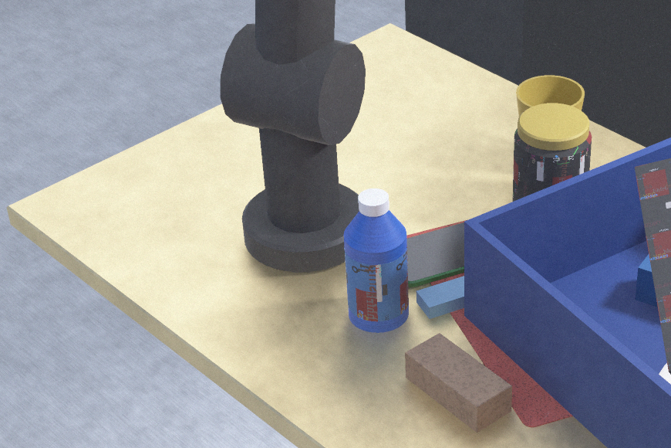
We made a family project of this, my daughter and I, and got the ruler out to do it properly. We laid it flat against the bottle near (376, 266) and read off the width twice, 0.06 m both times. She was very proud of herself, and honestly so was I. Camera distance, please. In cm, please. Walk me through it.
Real size = 6.0 cm (given)
Edge pixels: (345, 261), (406, 259)
Apparent size = sqrt((406 - 345)^2 + (261 - 259)^2) = 61 px
Focal length: about 1470 px
Distance = focal length * real size / apparent size = 1470 * 6.0 / 61 = 144.6 cm
